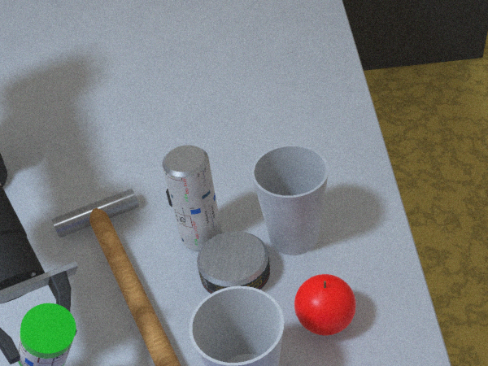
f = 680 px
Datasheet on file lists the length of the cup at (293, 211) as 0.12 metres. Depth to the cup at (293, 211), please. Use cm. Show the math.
Physical size ~ 12.0 cm (given)
Edge pixels: (289, 145), (289, 254)
Size in pixels = 254 - 145 = 109 px
Distance from the camera = focal length * physical size / size in pixels = 680 * 12.0 / 109 = 74.9 cm
